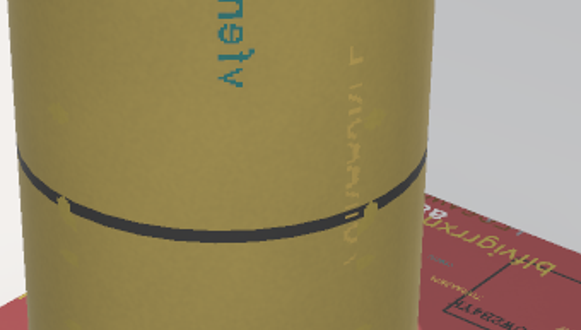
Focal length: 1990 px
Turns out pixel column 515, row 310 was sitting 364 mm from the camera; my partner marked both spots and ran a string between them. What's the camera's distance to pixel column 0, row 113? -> Depth: 458 mm.
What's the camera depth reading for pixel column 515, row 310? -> 364 mm.
